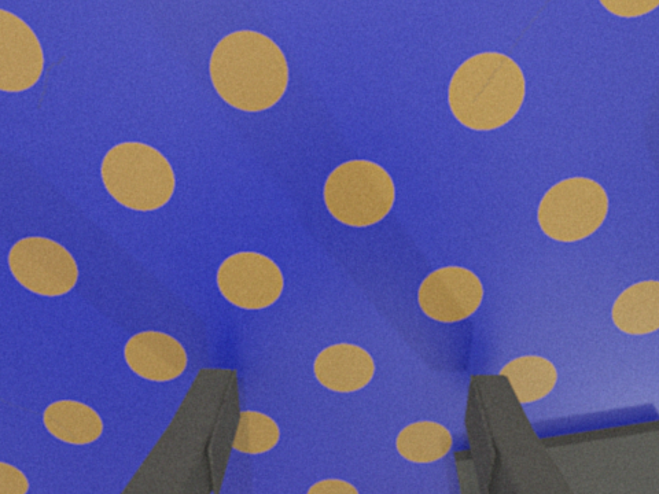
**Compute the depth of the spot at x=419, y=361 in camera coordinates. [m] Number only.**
0.162

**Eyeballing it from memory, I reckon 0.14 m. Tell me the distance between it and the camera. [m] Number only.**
0.162

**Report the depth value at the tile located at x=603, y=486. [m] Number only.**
0.176

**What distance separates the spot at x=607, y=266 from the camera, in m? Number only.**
0.146

